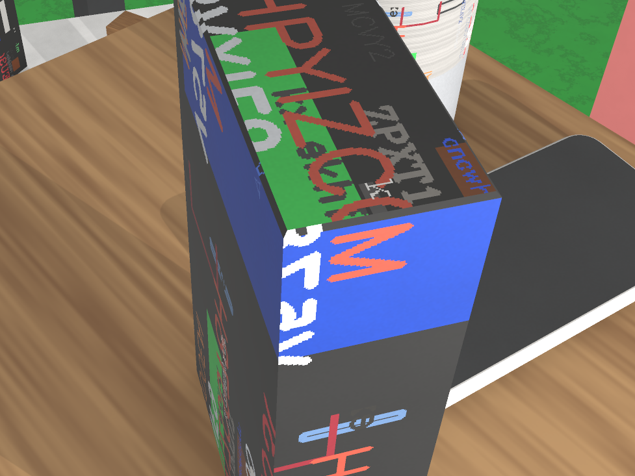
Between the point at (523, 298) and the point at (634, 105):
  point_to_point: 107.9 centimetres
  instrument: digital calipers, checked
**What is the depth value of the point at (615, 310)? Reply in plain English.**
The camera is 33.3 centimetres from the point at (615, 310).

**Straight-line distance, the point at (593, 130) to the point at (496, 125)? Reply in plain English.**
Straight line: 4 centimetres.

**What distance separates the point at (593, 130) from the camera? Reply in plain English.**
Depth: 40.4 centimetres.

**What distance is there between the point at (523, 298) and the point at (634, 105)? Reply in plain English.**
Straight line: 107.9 centimetres.

